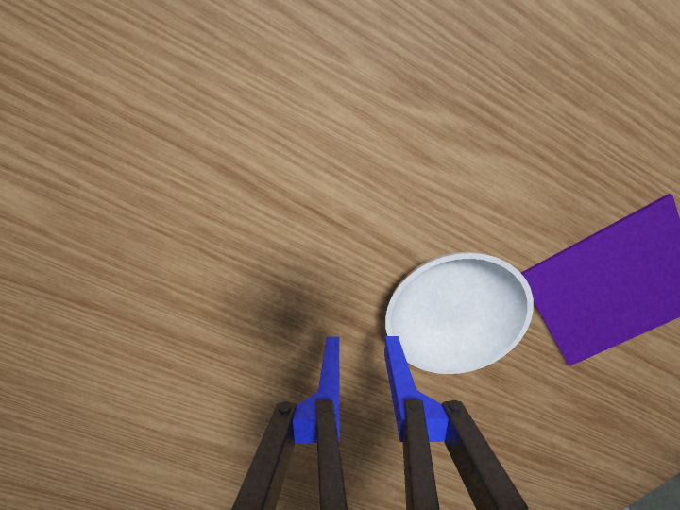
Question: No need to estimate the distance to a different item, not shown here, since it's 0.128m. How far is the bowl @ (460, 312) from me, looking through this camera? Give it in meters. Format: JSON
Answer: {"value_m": 0.21}

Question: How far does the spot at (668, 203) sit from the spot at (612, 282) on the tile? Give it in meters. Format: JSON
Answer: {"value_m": 0.05}

